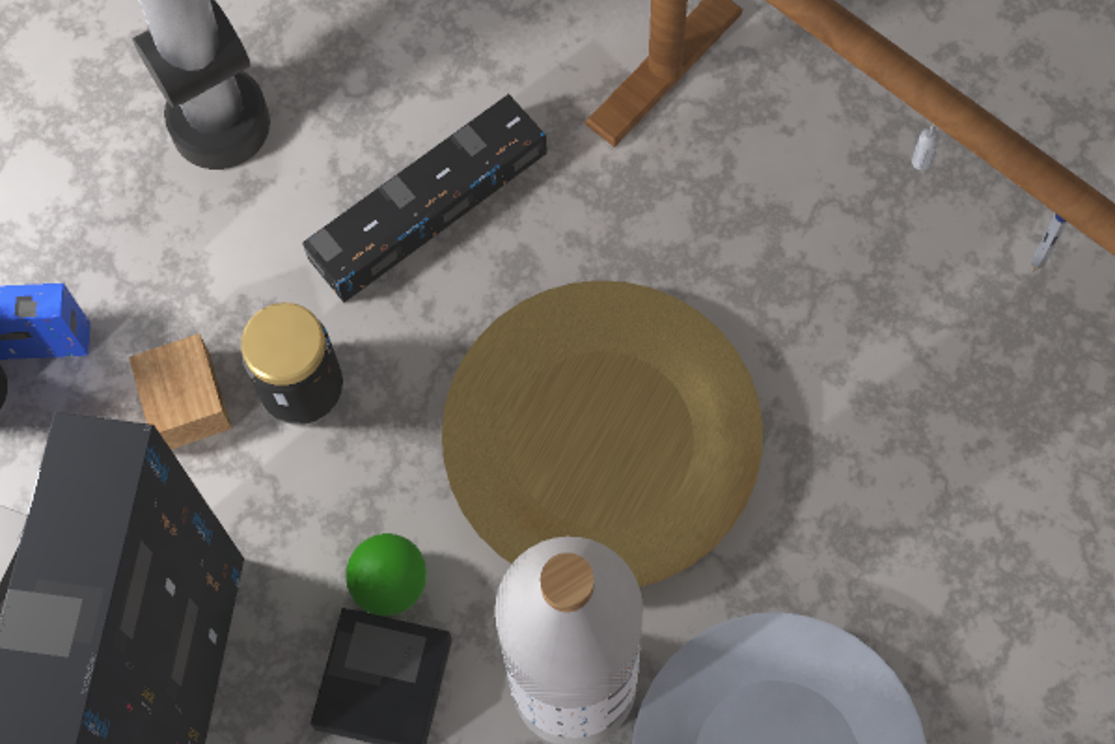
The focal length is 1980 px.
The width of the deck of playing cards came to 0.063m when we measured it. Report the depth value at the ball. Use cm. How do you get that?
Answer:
Physical span ~ 5.5 cm
Endpoints: (345, 574), (426, 574)
Apparent span = 426 - 345 = 81 px
Distance from the camera = focal length * physical span / apparent span = 1980 * 5.5 / 81 = 134.4 cm
